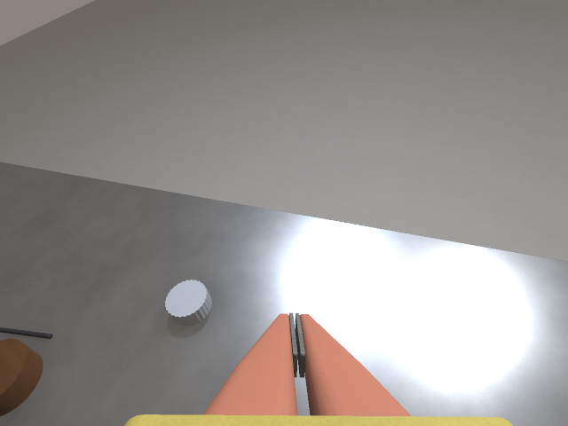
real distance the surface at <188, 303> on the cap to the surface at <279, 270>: 9cm
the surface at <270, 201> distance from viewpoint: 158cm
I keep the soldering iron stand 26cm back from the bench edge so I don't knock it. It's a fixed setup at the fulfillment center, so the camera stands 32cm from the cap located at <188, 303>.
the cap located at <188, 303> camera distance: 32cm
